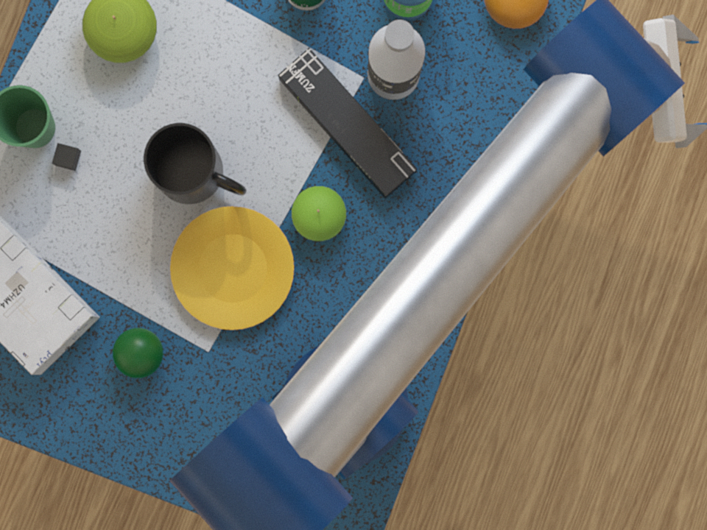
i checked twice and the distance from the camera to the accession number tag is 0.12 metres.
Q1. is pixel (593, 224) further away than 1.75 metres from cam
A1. yes

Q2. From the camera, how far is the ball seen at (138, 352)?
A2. 1.87 metres

